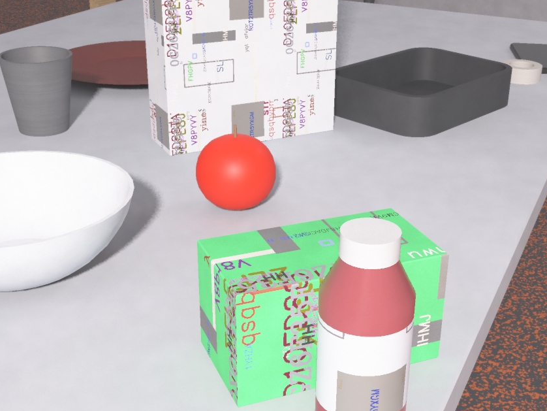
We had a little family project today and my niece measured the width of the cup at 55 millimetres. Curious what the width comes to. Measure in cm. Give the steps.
Physical span = 5.5 cm (as stated)
No estimate is needed, so the answer is 5.5 cm.
